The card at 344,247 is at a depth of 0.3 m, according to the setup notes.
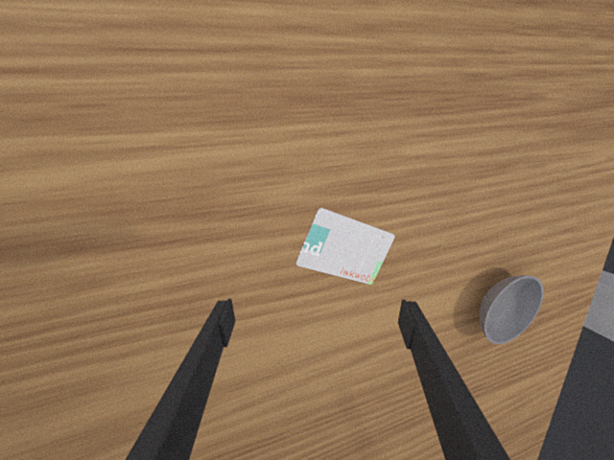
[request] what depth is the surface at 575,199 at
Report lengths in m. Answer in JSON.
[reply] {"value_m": 0.409}
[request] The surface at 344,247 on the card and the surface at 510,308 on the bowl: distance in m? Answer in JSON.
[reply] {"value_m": 0.307}
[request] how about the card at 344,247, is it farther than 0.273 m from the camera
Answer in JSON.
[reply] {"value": true}
